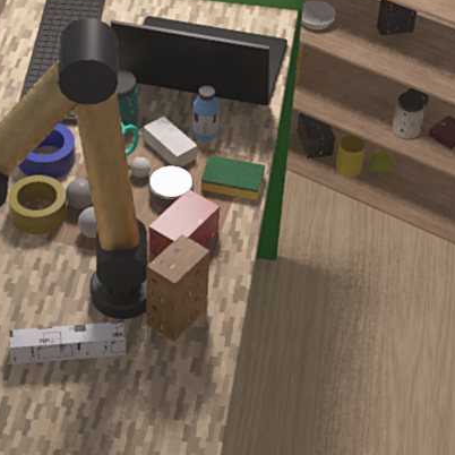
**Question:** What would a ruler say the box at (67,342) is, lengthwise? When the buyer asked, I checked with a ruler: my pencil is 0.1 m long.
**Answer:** 0.19 m

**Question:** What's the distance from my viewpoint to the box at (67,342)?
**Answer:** 2.19 m

